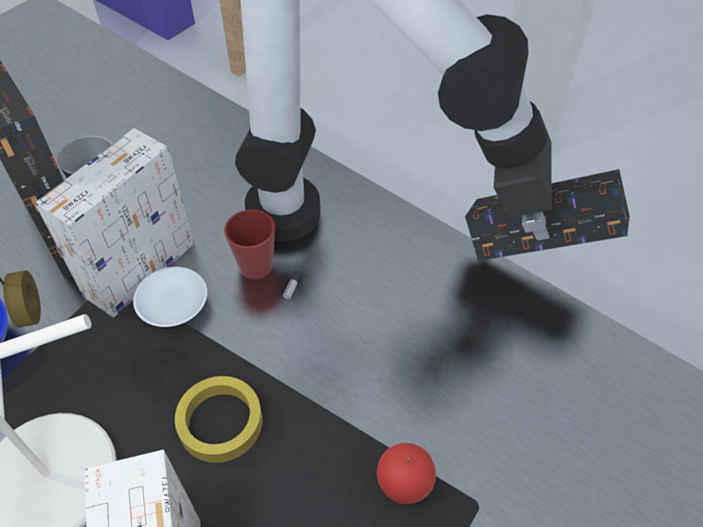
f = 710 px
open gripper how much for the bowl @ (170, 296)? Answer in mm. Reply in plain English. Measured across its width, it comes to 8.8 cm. According to the information above, 88mm.
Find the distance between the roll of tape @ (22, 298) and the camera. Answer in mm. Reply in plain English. Depth: 709mm.
